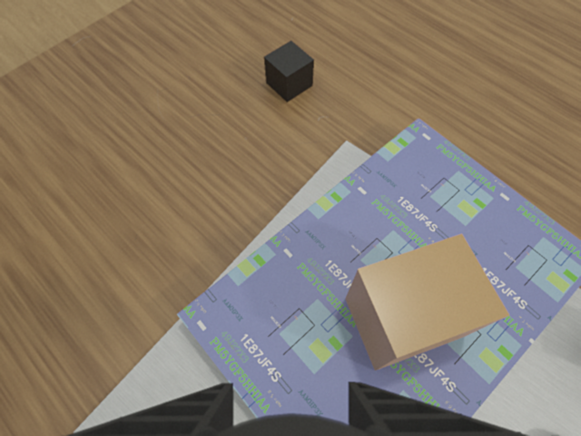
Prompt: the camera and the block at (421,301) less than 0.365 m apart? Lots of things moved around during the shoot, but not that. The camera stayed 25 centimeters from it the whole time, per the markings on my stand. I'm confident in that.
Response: Yes

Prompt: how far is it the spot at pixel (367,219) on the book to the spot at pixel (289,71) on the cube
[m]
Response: 0.18

